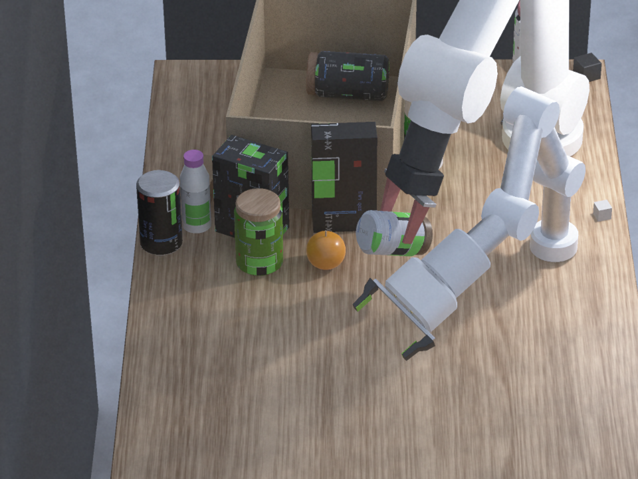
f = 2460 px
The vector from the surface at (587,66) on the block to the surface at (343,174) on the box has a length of 0.58 m.
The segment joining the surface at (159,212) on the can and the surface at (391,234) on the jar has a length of 0.37 m.
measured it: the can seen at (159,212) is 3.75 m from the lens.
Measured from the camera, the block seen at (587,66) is 4.14 m away.
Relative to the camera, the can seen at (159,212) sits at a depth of 3.75 m.
